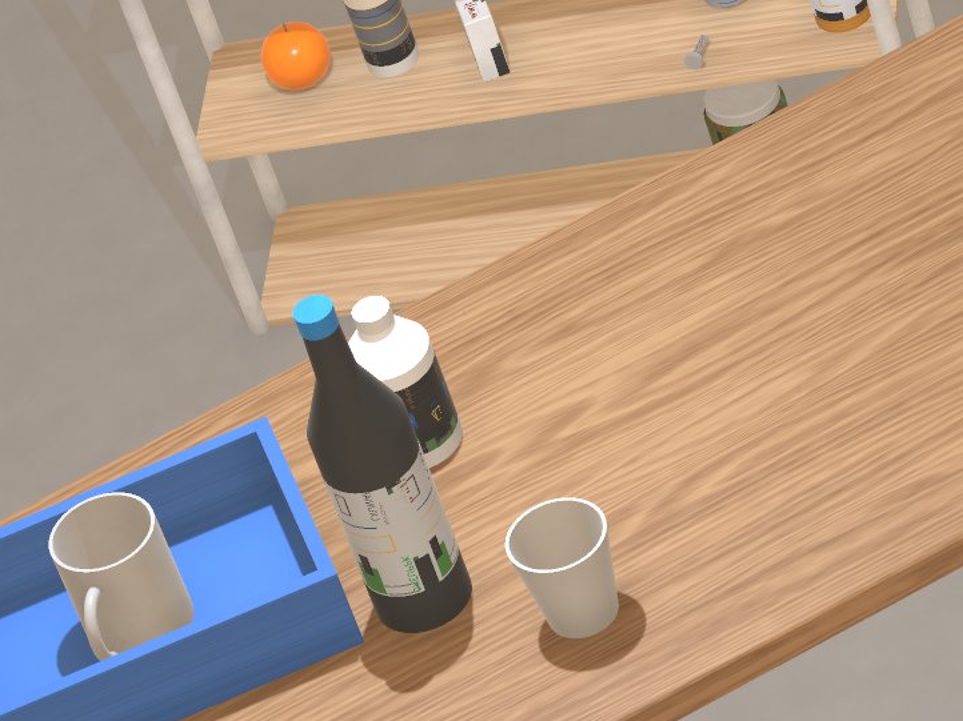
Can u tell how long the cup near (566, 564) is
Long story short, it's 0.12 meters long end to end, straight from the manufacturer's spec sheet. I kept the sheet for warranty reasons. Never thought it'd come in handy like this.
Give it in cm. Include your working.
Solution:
Actual size ≈ 12.0 cm (as stated)
There's nothing to calculate: the length is 12.0 cm.
